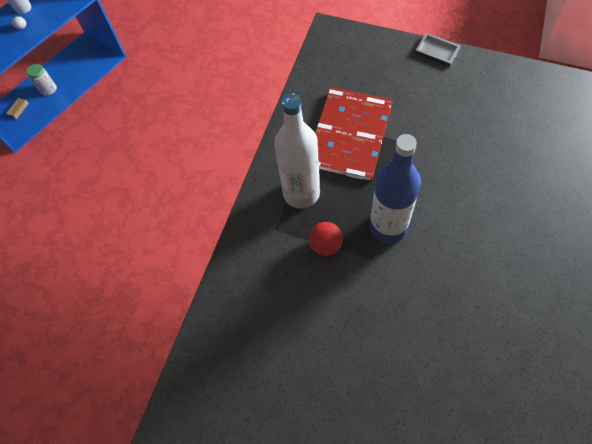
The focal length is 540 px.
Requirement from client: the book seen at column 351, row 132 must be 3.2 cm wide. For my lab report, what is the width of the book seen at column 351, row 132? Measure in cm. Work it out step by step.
Depth ~ 115.8 cm
Endpoints: (318, 125), (381, 141)
Size in pixels = sqrt((381 - 318)**2 + (141 - 125)**2) = 65 px
Real size = depth * size in pixels / focal length = 115.8 * 65 / 540 = 13.9 cm
